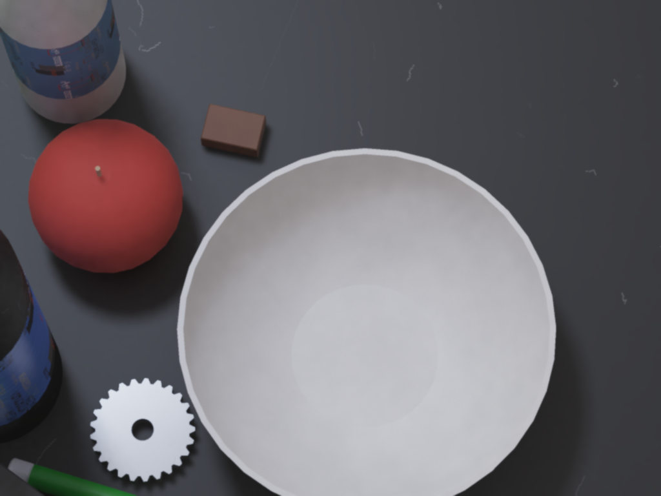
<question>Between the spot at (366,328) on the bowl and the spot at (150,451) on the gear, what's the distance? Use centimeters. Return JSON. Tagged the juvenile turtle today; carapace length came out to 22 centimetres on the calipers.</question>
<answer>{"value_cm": 13}</answer>
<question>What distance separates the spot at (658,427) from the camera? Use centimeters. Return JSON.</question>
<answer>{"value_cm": 127}</answer>
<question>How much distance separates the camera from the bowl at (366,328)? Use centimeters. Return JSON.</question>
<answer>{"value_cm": 128}</answer>
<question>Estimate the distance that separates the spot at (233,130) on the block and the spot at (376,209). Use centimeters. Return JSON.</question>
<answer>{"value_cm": 9}</answer>
